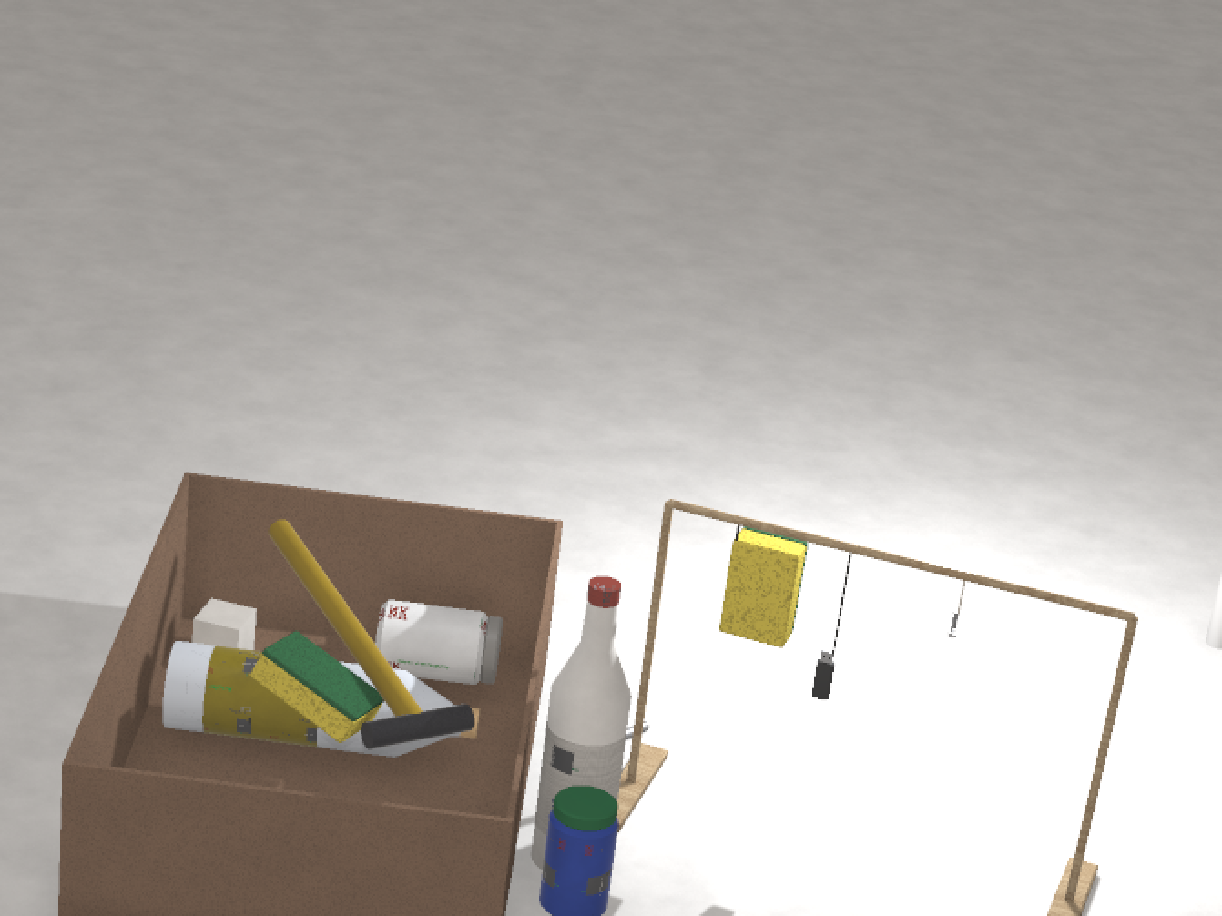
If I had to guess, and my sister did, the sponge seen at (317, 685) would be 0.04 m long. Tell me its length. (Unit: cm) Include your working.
Distance from the camera: about 296.8 cm
Endpoints: (267, 649), (363, 720)
Size in the image = sqrt((363 - 267)^2 + (720 - 649)^2) = 119 px
Focal length: about 3070 px
Real size = distance from the camera * size in the image / focal length = 296.8 * 119 / 3070 = 11.5 cm
